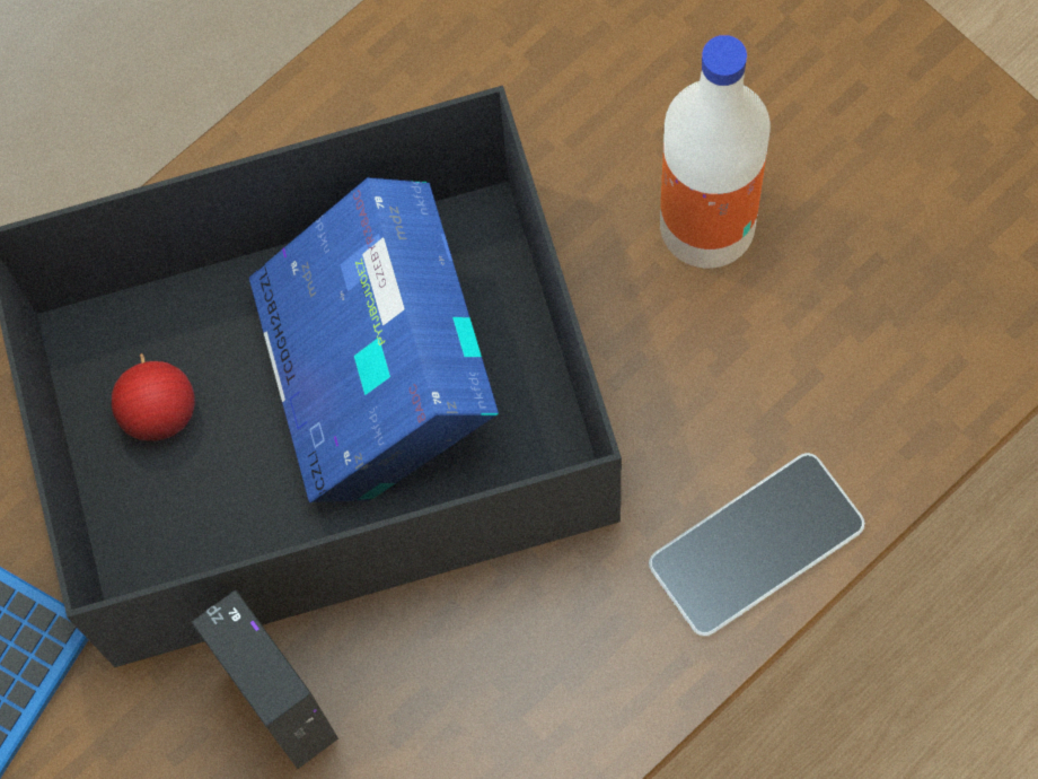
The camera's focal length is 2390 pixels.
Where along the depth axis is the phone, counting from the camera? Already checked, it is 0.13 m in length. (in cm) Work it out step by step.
True size = 13.0 cm (given)
Opposite edges: (672, 601), (840, 487)
Apparent size = √((840 - 672)² + (601 - 487)²) = 203 px
Depth = focal length × true size / apparent size = 2390 × 13.0 / 203 = 153.1 cm
